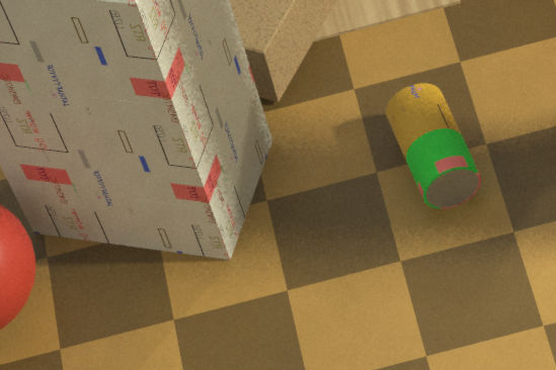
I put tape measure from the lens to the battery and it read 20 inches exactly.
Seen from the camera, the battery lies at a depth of 20 inches.
